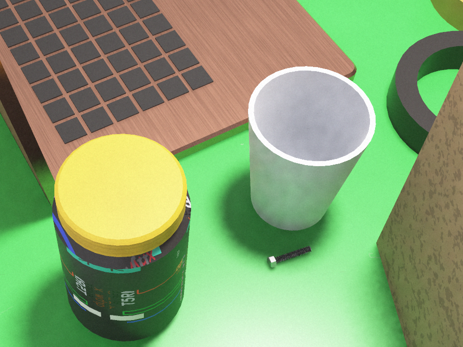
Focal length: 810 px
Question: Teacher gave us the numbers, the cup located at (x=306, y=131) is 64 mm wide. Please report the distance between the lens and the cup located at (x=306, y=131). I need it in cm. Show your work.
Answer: Real size = 6.4 cm (from the question)
Endpoints: (248, 113), (347, 176)
Size in the image = √((347 - 248)² + (176 - 113)²) = 117 px
Depth = focal length × real size / size in the image = 810 × 6.4 / 117 = 44.3 cm
